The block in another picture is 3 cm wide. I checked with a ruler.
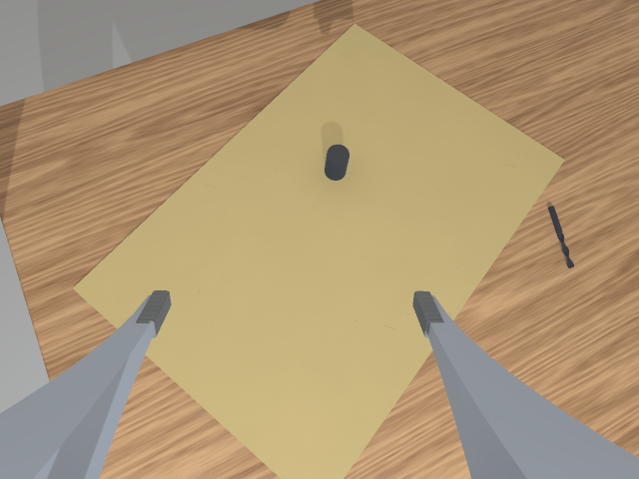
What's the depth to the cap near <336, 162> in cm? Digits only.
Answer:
40.9
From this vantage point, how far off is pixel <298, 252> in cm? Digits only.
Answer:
40.9
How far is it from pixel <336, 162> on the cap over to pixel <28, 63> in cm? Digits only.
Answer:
150.9
